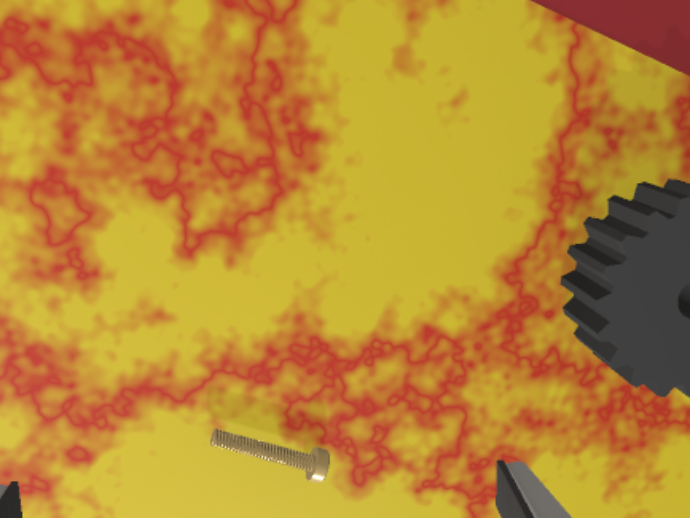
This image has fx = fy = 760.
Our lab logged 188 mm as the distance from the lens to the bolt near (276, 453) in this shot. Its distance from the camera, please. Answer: 188 mm
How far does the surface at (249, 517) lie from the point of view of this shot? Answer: ~198 mm
